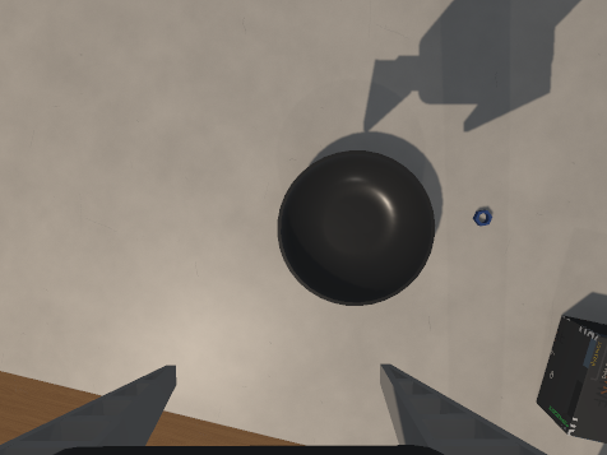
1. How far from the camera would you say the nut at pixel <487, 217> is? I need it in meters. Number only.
0.35
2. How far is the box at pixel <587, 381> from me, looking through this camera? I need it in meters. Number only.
0.32
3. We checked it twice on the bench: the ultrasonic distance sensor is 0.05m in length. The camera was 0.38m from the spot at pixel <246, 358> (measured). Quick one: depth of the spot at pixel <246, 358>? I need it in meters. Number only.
0.38
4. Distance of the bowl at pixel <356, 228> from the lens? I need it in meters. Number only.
0.36
